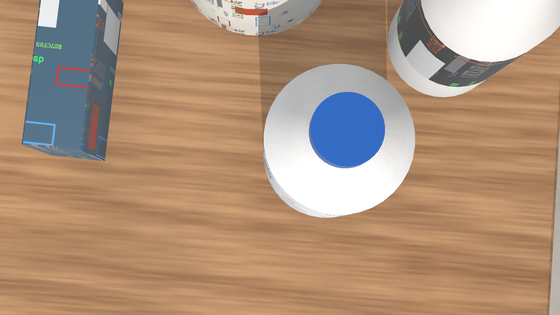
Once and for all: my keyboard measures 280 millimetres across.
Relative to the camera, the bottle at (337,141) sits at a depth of 406 millimetres.
